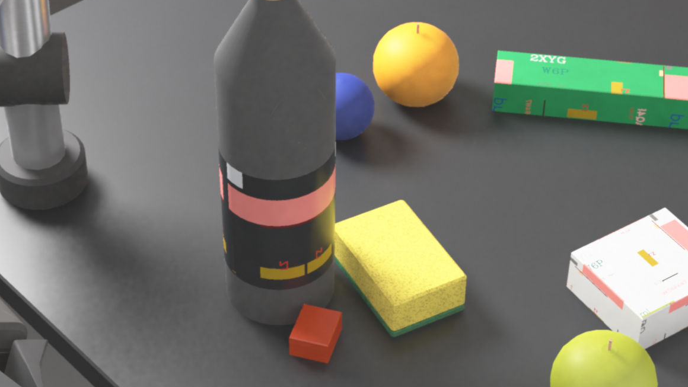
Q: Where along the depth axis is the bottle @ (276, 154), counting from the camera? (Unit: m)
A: 1.21 m
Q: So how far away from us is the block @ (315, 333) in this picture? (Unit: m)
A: 1.297 m
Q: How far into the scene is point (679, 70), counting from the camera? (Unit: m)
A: 1.521 m
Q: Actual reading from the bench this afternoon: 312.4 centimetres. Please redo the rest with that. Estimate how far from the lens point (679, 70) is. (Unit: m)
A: 3.124 m
